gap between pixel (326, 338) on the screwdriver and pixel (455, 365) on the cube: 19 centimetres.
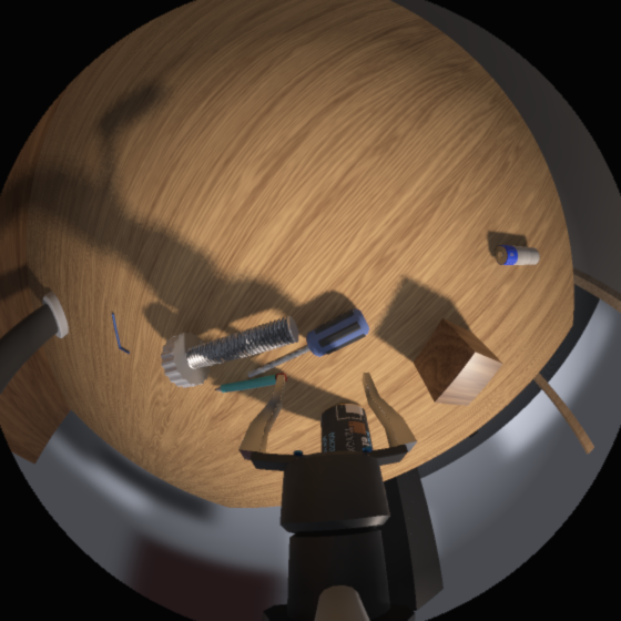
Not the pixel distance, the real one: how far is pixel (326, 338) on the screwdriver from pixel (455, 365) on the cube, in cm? 19
